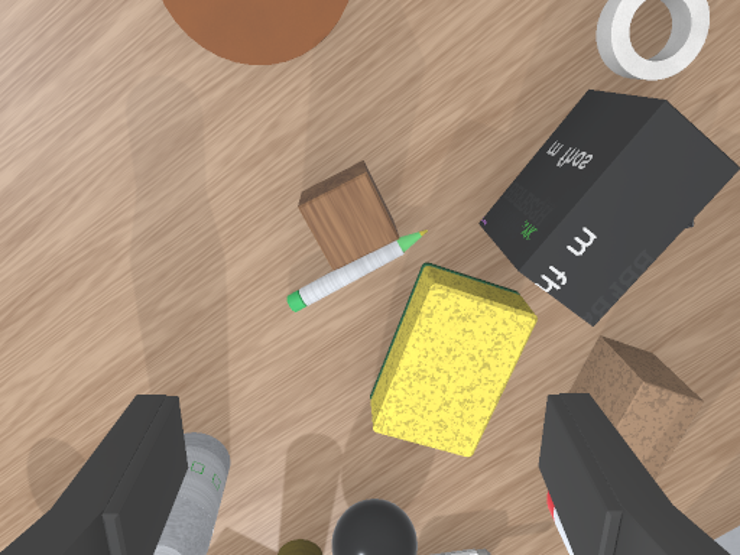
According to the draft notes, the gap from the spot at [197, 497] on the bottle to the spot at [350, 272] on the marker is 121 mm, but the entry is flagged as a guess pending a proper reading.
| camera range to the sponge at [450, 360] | 345 mm |
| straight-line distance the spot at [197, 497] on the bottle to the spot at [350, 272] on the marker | 156 mm |
